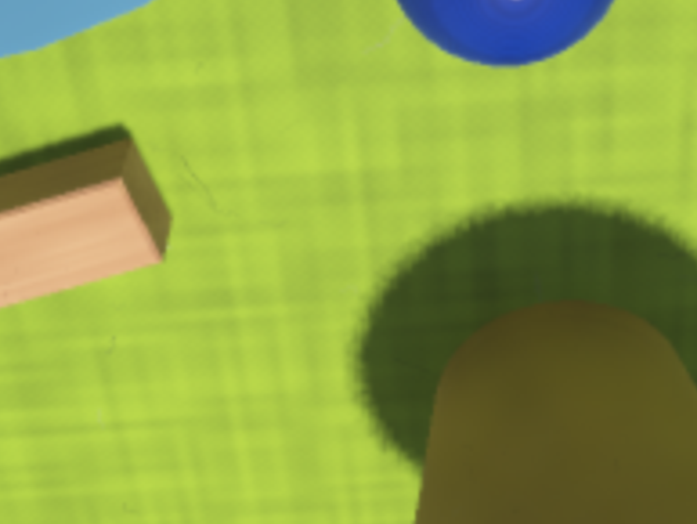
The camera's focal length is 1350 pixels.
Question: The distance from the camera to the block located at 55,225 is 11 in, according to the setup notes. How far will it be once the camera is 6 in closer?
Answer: 5 in.

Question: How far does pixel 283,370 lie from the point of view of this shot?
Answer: Approx. 12.8 in.

